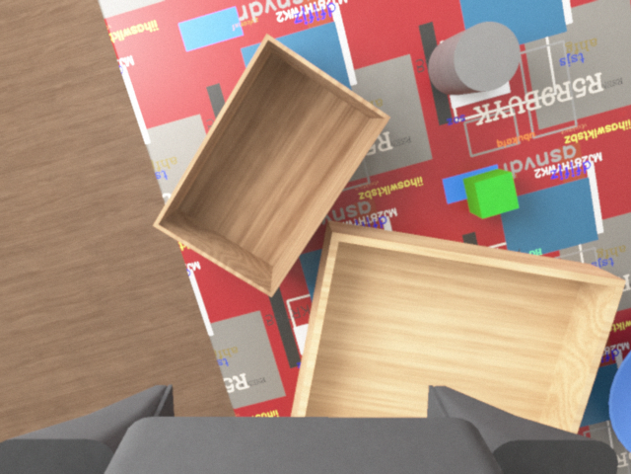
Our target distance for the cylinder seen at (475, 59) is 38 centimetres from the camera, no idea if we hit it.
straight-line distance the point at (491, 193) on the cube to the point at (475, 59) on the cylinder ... 12.2 centimetres
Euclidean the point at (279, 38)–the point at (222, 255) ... 19.9 centimetres
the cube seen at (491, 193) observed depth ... 47.5 centimetres
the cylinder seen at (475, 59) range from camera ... 40.9 centimetres
